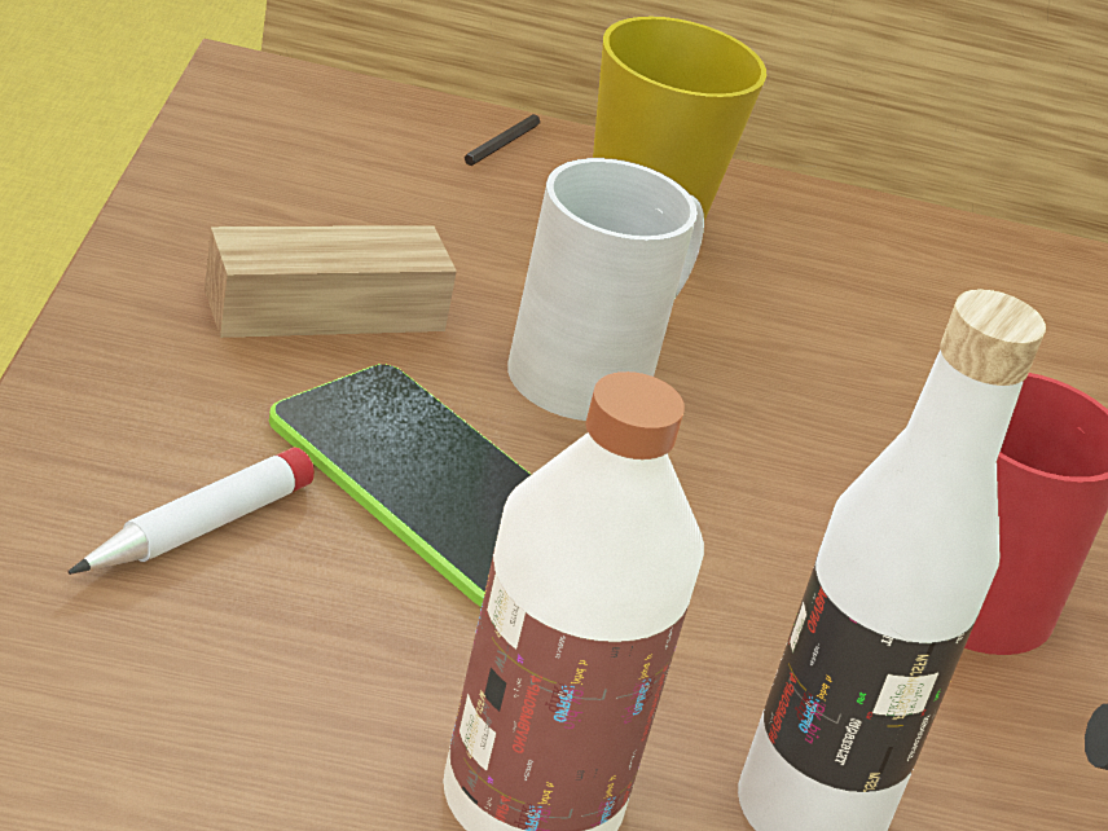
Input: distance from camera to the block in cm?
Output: 93 cm
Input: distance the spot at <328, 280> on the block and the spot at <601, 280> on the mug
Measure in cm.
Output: 13.5 cm
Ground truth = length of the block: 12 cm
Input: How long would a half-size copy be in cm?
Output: 6 cm
